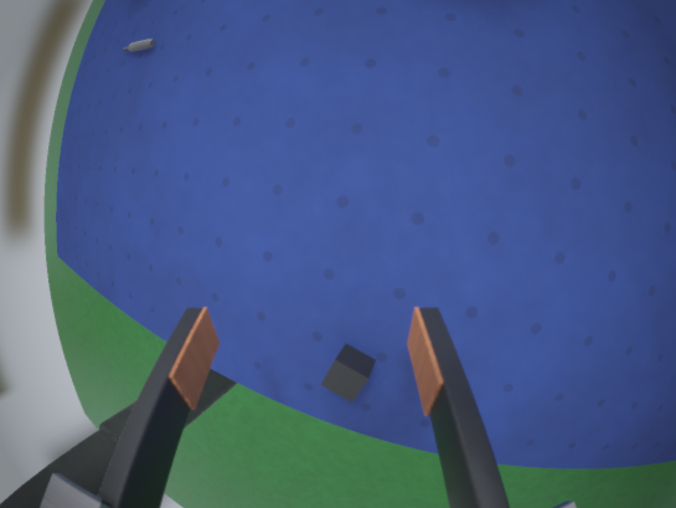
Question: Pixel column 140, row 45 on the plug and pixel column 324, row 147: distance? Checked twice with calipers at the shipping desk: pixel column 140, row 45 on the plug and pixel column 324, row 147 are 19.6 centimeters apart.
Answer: 19.6 centimeters.

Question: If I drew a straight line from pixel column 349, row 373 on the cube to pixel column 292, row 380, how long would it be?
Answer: 4.8 centimeters.

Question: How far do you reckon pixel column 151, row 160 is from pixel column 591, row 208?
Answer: 25.4 centimeters.

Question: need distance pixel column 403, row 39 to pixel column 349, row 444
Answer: 158 centimeters.

